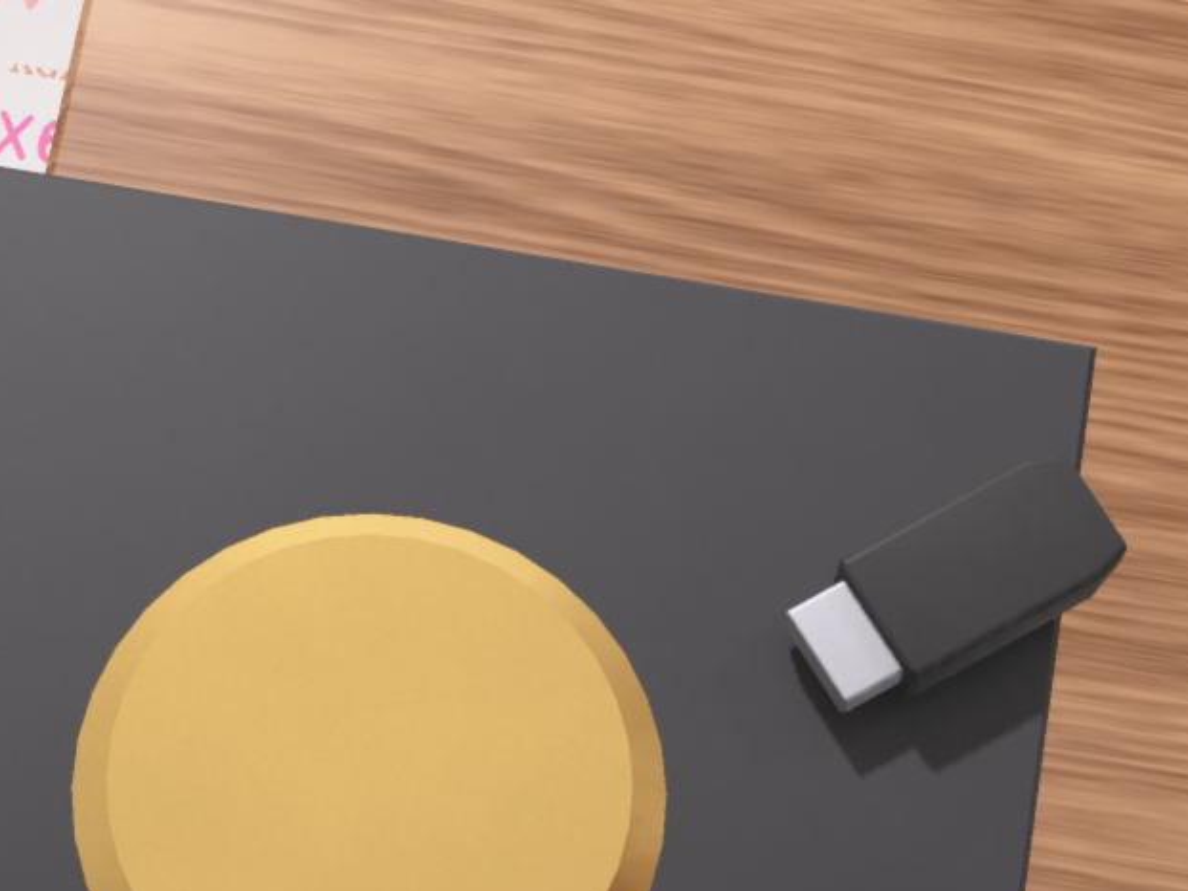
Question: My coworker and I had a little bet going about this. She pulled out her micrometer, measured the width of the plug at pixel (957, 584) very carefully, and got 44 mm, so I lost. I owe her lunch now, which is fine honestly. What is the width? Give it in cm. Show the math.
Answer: True size ≈ 4.4 cm (from the question)
Answer: 4.4 cm
